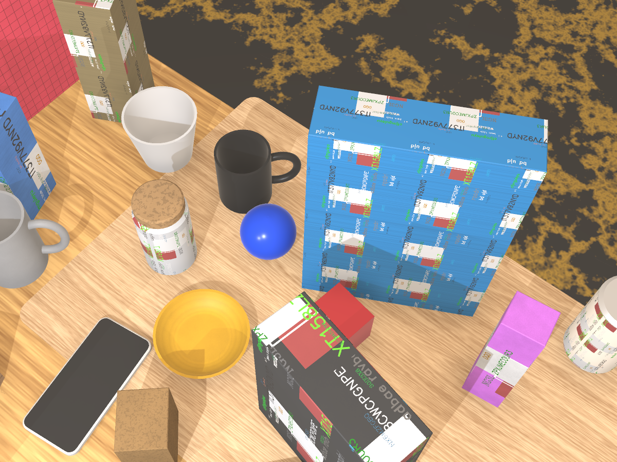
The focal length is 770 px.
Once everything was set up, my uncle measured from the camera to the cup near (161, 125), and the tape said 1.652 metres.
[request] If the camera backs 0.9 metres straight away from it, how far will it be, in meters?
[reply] 2.552
